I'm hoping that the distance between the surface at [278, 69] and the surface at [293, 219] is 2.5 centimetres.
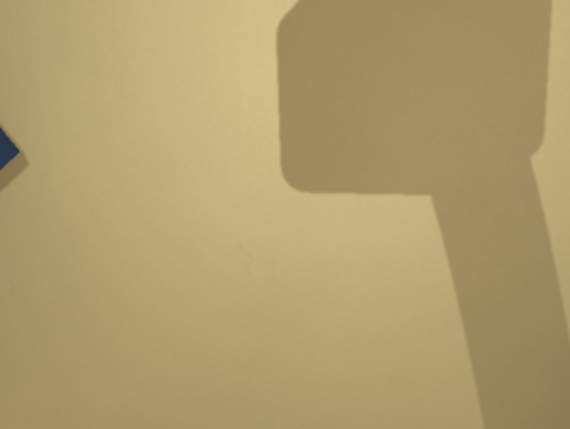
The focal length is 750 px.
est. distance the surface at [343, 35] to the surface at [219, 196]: 3.1 centimetres
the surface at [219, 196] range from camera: 12.4 centimetres
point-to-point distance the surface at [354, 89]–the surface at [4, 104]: 5.7 centimetres
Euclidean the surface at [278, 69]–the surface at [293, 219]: 2.3 centimetres
